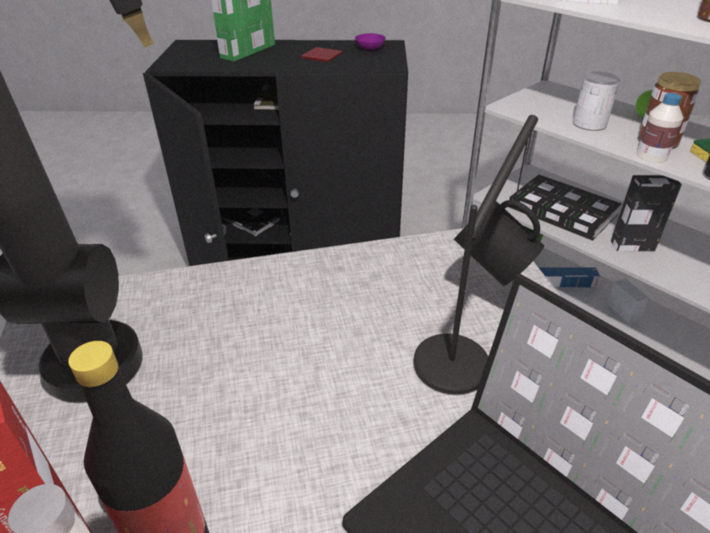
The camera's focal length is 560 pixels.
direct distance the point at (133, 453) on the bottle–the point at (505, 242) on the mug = 57 cm
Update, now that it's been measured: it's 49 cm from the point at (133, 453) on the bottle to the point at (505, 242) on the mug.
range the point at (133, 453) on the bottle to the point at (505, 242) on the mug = 49 cm
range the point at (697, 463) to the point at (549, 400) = 13 cm
